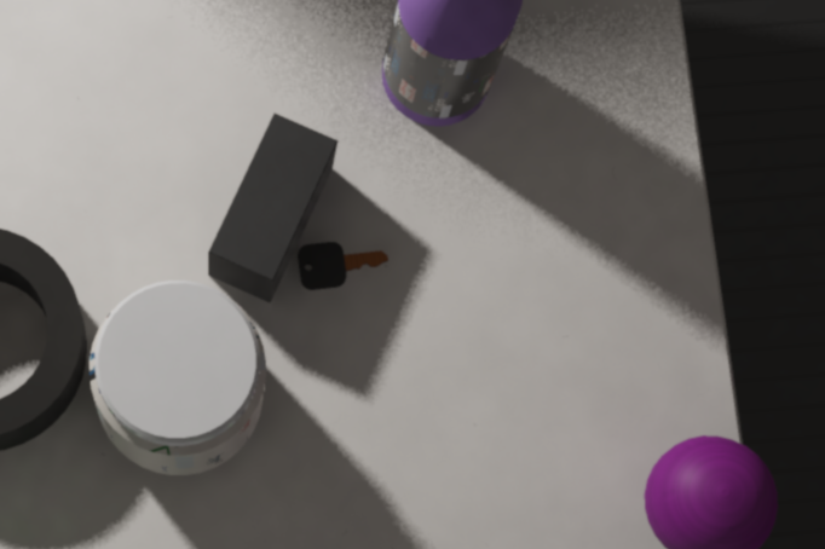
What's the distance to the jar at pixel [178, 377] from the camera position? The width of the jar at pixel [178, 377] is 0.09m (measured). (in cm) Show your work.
Physical size = 9.0 cm (given)
Endpoints: (90, 377), (265, 377)
Size in pixels = 265 - 90 = 175 px
Focal length ≈ 2250 px
Distance = focal length * physical size / size in pixels = 2250 * 9.0 / 175 = 115.7 cm
